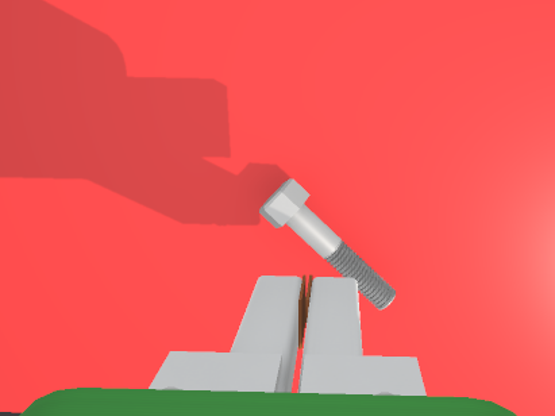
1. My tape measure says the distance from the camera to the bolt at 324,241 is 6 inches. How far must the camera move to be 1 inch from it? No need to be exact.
5 inches
